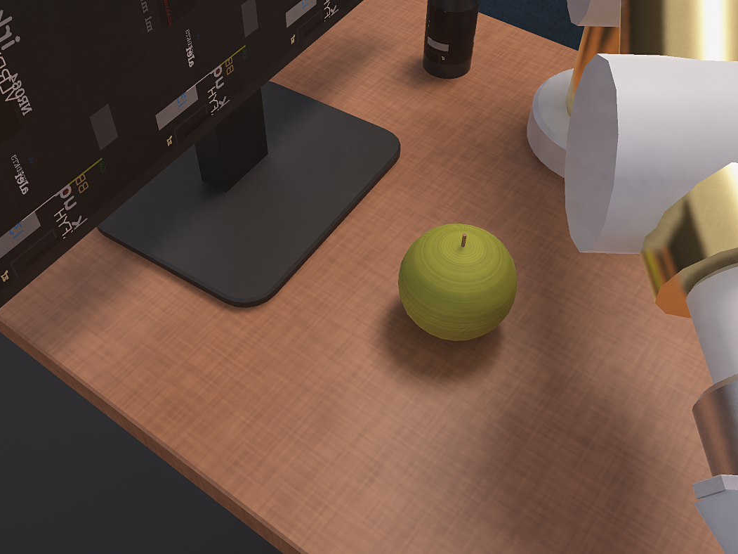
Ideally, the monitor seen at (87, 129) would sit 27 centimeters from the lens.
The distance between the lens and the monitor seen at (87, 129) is 45 centimeters.
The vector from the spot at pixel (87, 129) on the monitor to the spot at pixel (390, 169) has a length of 27 centimeters.
